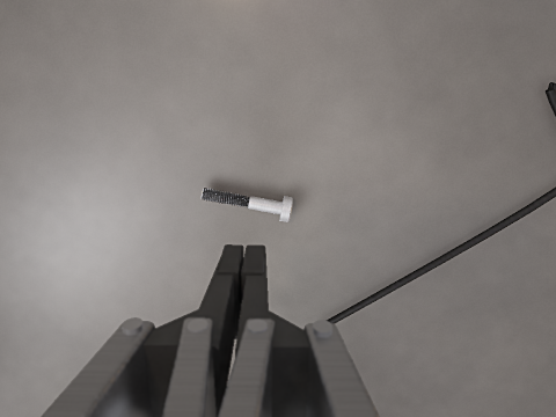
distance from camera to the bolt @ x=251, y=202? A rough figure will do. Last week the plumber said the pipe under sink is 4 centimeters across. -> It's roughly 23 centimeters from the lens.
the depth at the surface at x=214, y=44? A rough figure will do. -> Around 21 centimeters.
